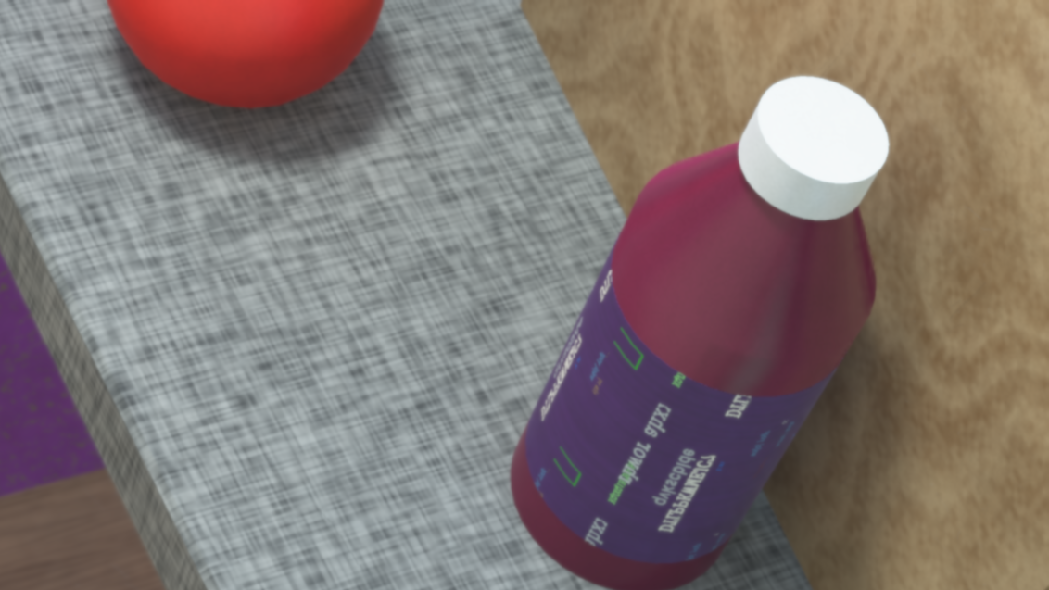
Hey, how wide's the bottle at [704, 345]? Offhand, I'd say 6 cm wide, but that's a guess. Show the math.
Distance from the camera ≈ 66.1 cm
Opposite edges: (603, 266), (819, 397)
Span in the image = sqrt((819 - 603)^2 + (397 - 266)^2) = 253 px
Focal length ≈ 2840 px
Physical span = distance from the camera * span in the image / focal length = 66.1 * 253 / 2840 = 5.9 cm
